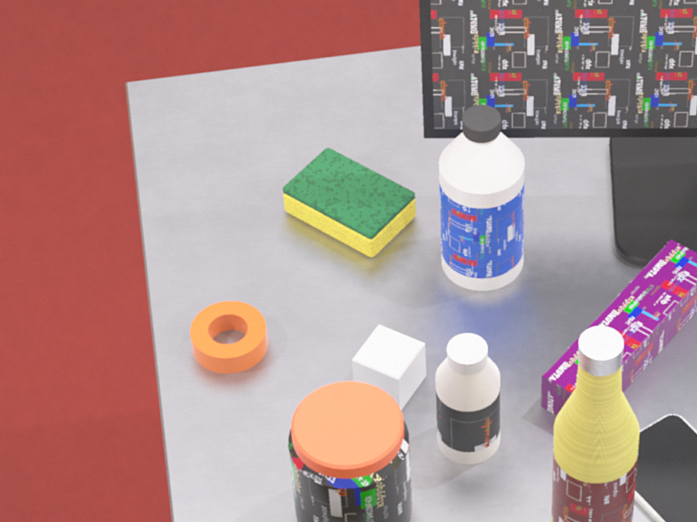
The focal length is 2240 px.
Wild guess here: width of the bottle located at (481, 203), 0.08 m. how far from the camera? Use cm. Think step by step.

Real size ≈ 6.7 cm
Endpoints: (440, 197), (524, 197)
Size in pixels = 524 - 440 = 84 px
Distance from the camera = focal length * real size / size in pixels = 2240 * 6.7 / 84 = 178.7 cm
